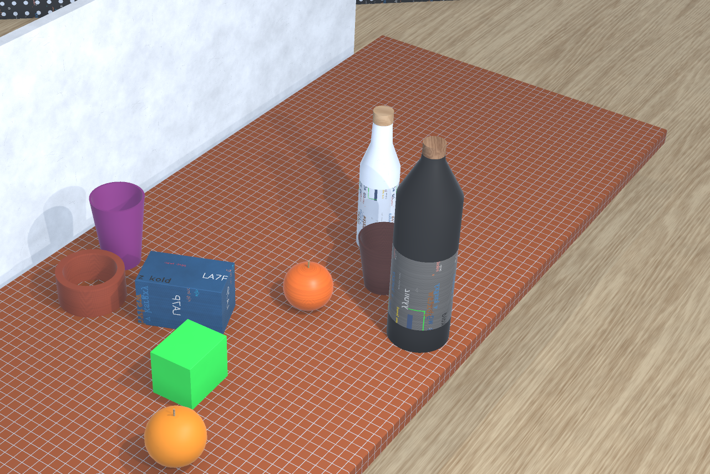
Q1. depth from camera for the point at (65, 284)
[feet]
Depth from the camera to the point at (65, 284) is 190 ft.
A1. About 5.7 ft, going by the photo. Is 190 ft a typo?

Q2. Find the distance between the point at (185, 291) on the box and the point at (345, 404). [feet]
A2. around 0.9 ft

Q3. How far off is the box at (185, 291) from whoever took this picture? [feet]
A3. around 5.5 ft

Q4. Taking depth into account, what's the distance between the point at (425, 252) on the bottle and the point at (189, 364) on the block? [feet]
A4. around 1.1 ft

